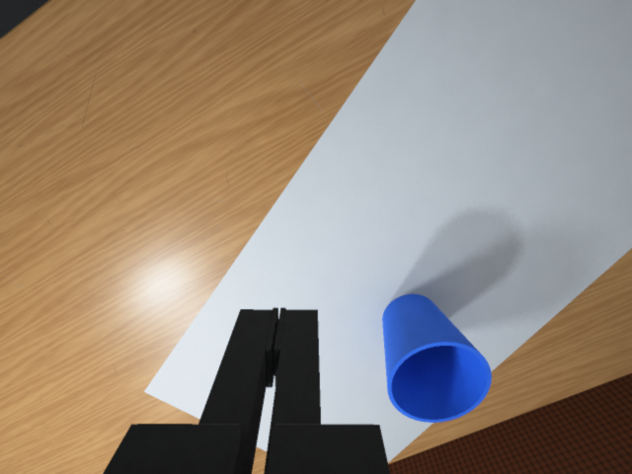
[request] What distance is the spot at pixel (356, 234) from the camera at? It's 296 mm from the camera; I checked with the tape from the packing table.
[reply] 296 mm
